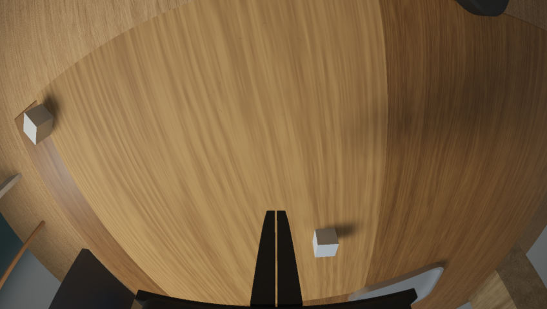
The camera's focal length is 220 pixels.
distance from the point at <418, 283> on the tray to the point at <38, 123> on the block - 629 millimetres.
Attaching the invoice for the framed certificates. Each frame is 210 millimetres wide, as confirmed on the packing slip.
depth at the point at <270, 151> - 182 millimetres.
